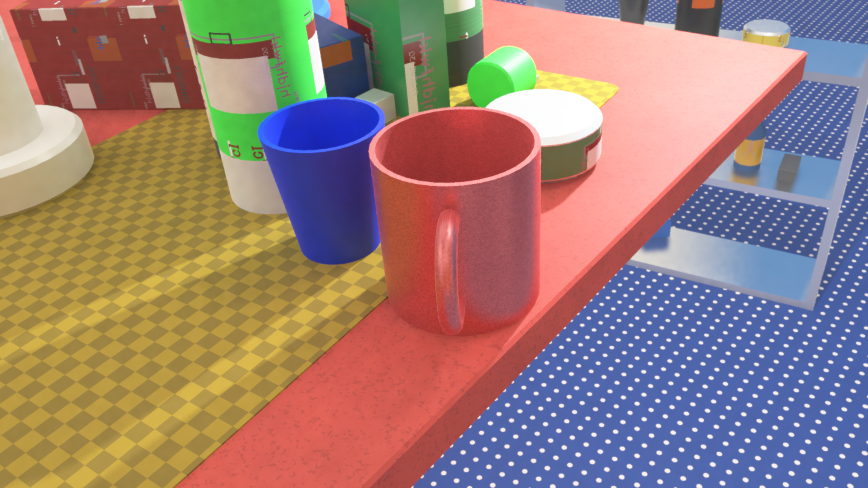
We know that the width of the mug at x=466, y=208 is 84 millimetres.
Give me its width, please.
84 millimetres
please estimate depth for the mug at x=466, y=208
373 millimetres
